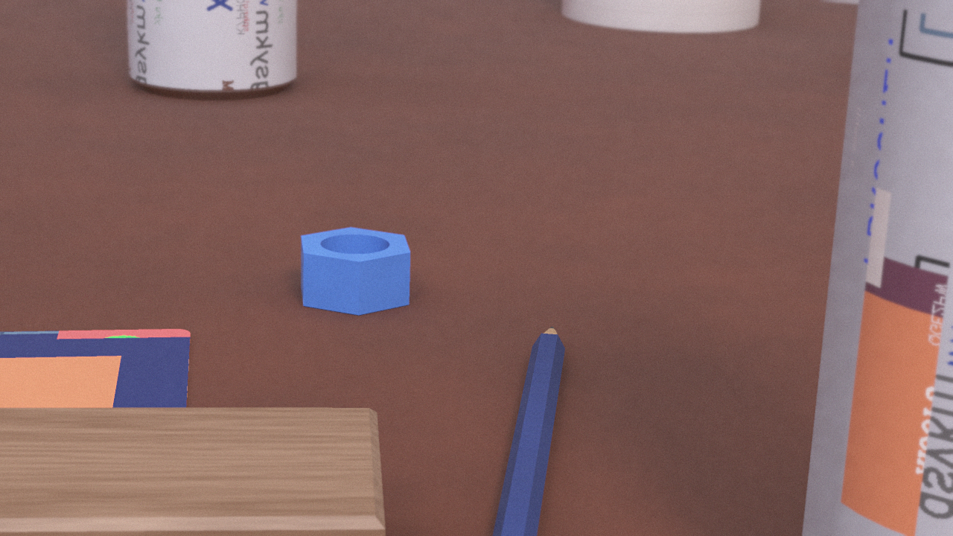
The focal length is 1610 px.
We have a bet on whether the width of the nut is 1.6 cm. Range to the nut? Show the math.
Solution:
Physical size ≈ 2.6 cm
Endpoints: (301, 271), (409, 271)
Apparent size = 409 - 301 = 108 px
Distance = focal length * physical size / apparent size = 1610 * 2.6 / 108 = 38.8 cm
